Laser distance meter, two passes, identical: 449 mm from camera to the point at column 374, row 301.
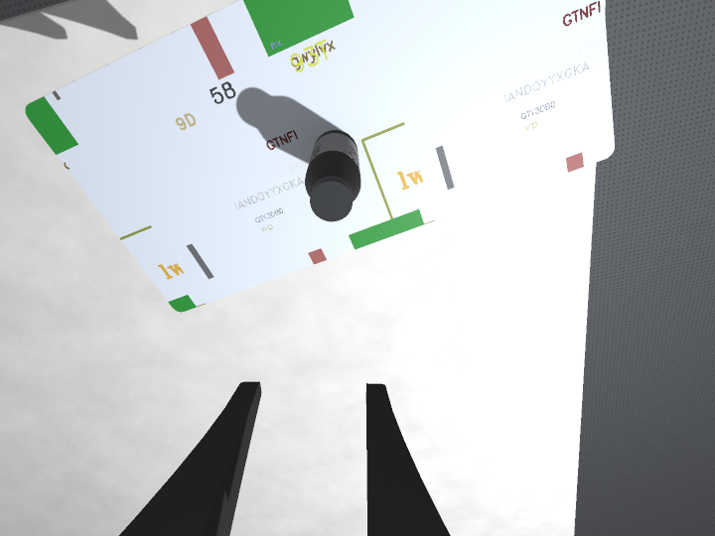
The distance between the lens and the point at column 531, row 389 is 523 mm.
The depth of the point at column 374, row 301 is 449 mm.
